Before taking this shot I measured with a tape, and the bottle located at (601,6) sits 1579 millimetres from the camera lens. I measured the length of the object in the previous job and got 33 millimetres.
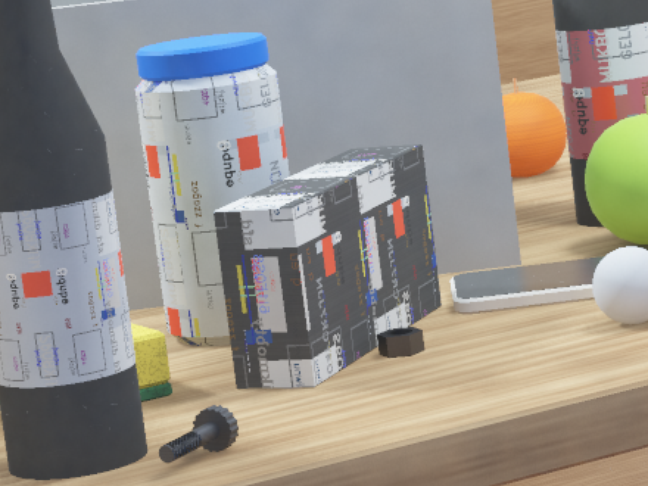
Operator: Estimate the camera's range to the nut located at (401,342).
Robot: Around 1323 millimetres
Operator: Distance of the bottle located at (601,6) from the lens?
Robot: 1579 millimetres
